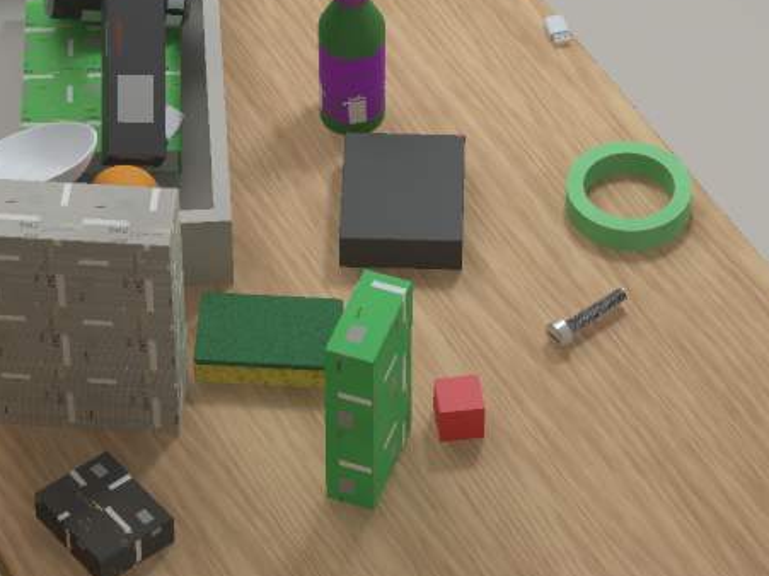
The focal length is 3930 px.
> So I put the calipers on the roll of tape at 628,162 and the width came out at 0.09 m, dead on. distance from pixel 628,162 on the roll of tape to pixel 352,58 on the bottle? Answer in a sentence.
It comes to 0.22 m.
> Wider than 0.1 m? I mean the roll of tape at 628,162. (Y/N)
N
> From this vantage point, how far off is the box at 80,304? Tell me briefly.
2.66 m.
